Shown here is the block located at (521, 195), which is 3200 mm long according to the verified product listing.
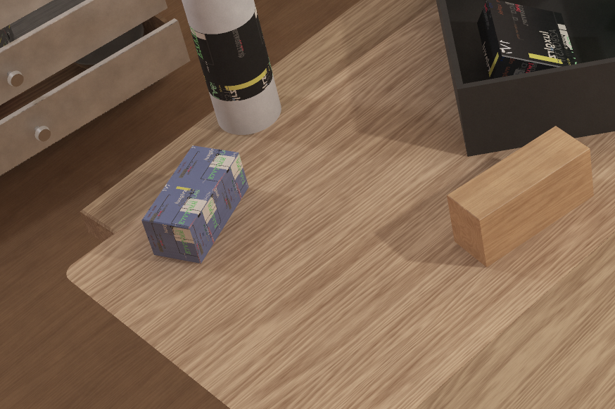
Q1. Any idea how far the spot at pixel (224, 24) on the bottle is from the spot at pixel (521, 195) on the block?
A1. 300 mm

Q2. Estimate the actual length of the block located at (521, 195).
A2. About 129 mm, going by the photo. Is 3200 mm a typo?

